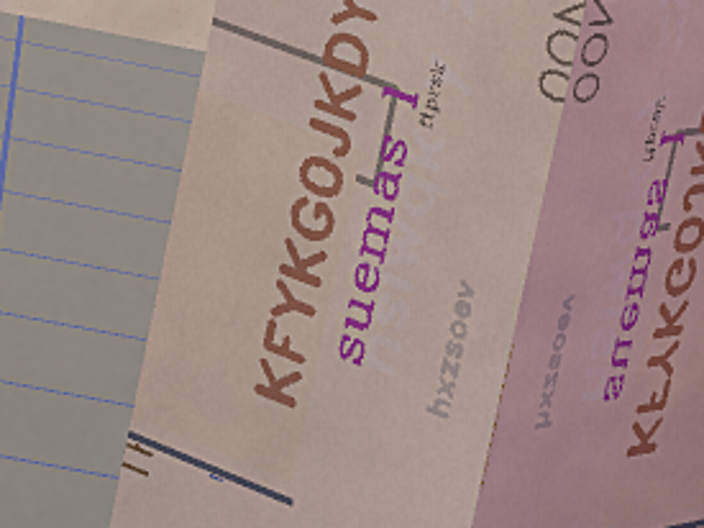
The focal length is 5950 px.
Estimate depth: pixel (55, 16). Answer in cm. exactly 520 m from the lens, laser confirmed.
Roughly 524.1 centimeters. The 520 m figure must have the wrong number or unit.
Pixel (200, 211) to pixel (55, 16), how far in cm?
~428.7 centimeters
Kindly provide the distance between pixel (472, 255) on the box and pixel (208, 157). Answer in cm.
~5.4 centimeters
